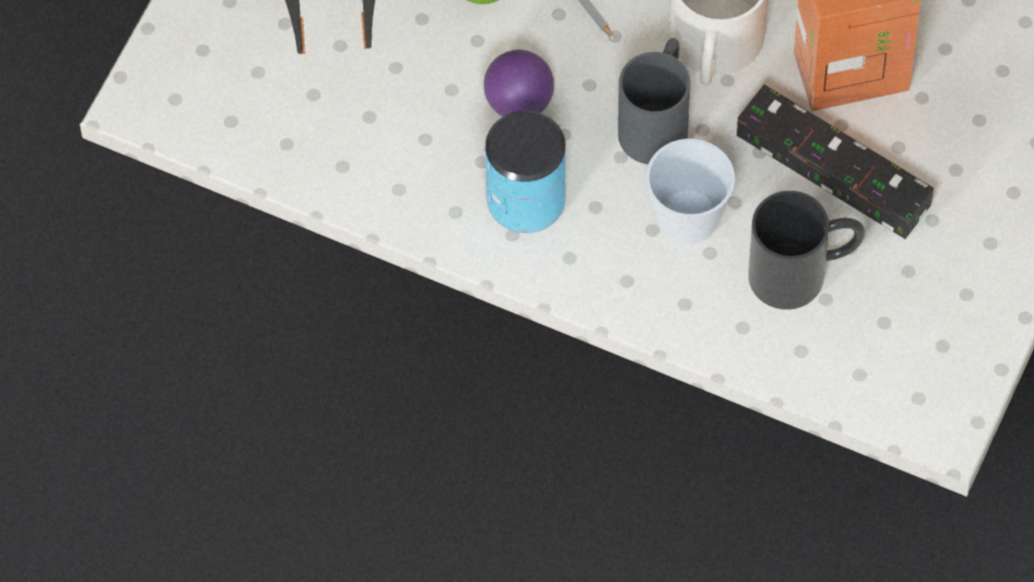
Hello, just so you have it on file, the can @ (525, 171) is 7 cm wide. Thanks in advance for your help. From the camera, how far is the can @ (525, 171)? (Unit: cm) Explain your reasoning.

Actual size = 7.0 cm (as stated)
Endpoints: (486, 171), (565, 171)
Size in the image = 565 − 486 = 79 px
Focal length ≈ 4840 px
Depth = focal length × actual size / size in the image = 4840 × 7.0 / 79 = 428.9 cm
